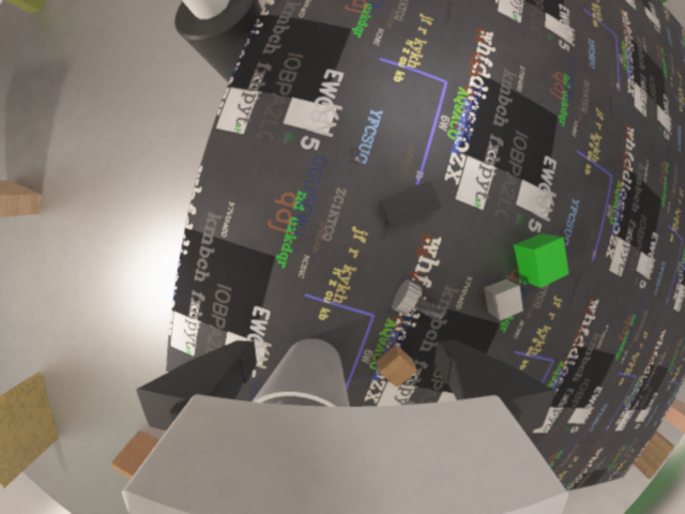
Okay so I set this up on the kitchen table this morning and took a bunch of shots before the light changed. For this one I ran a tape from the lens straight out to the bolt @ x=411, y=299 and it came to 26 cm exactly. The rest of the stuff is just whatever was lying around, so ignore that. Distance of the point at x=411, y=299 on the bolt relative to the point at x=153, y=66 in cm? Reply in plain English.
I get 162 centimeters.
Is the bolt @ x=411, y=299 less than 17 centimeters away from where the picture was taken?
No
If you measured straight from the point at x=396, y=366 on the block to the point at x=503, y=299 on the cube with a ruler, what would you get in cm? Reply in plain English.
I get 12.4 centimeters.
